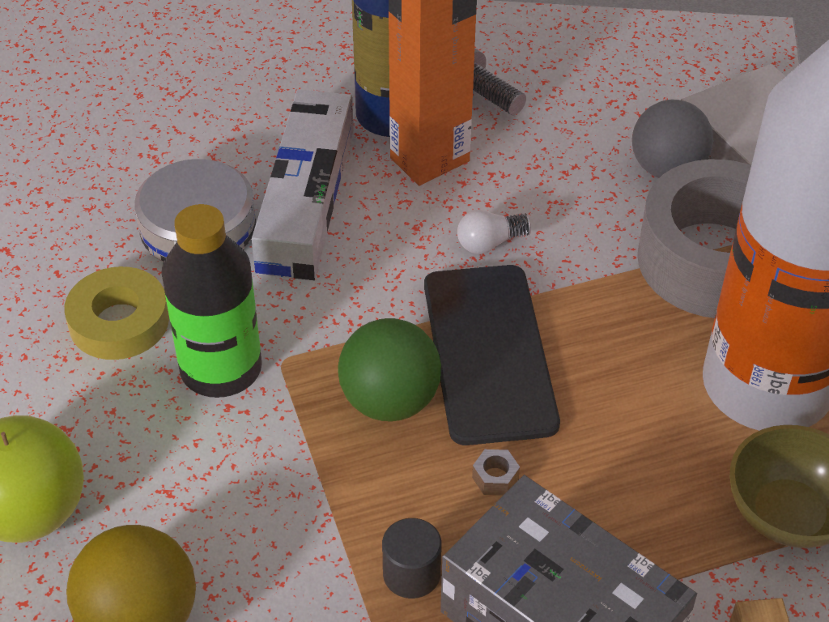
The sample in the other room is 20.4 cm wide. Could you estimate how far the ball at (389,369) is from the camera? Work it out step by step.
Actual size ≈ 6.5 cm
Edge pixels: (338, 369), (440, 369)
Size in the image = 440 - 338 = 102 px
Focal length ≈ 1460 px
Depth = focal length · actual size / size in the image = 1460 · 6.5 / 102 = 93.0 cm
